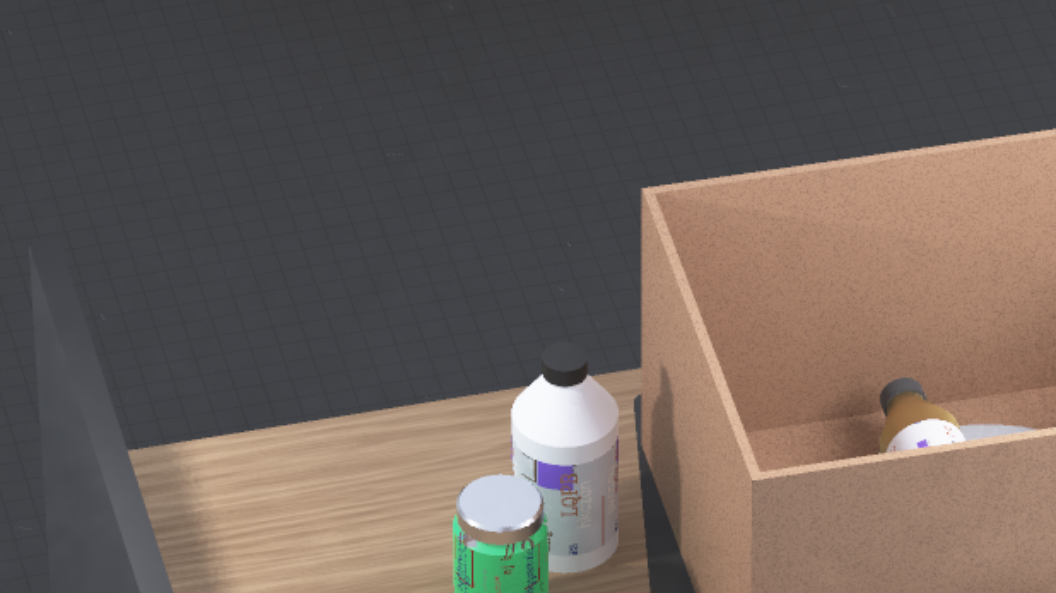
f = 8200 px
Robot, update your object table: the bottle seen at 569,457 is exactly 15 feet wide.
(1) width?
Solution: Roughly 0.2 feet. The 15 feet figure must have the wrong number or unit.
